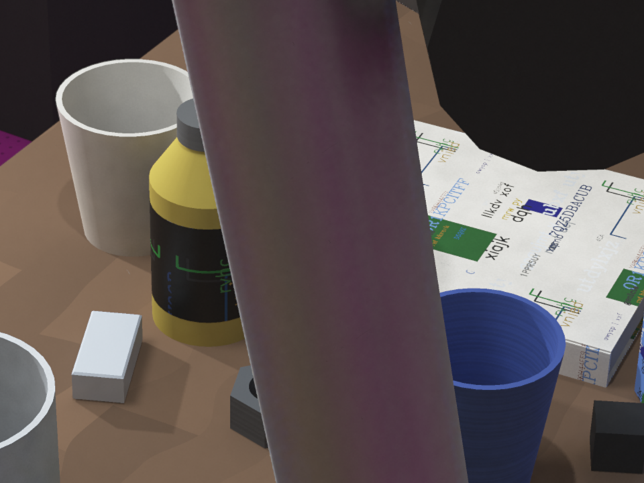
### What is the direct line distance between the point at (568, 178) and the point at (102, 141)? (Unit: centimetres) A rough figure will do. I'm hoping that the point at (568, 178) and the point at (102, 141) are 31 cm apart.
It comes to 26 cm.

